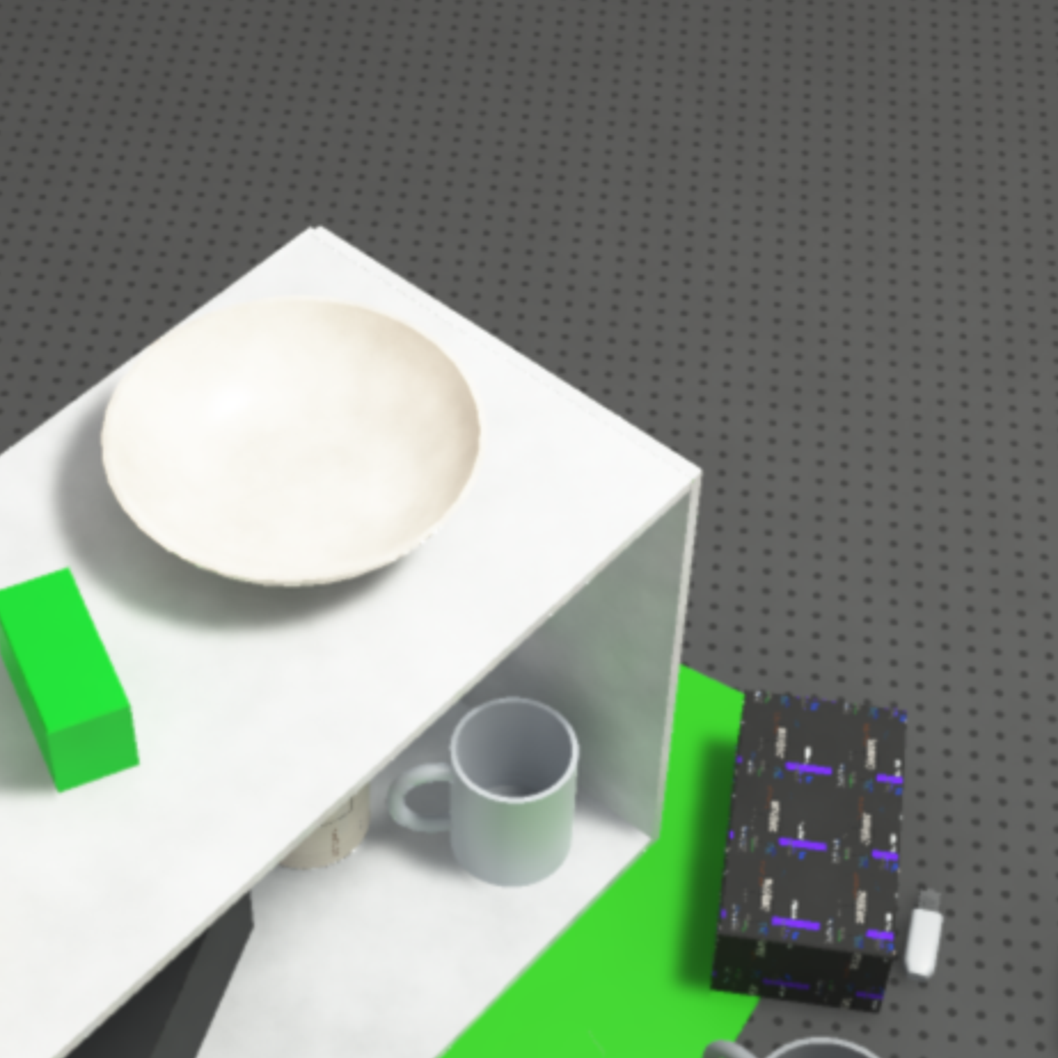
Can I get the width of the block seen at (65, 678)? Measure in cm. about 4.2 cm
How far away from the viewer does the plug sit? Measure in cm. about 145.9 cm
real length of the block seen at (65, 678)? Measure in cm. about 9.3 cm
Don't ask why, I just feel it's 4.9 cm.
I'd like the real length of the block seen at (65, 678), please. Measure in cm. about 9.3 cm
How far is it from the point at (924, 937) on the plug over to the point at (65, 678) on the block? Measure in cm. about 57.5 cm
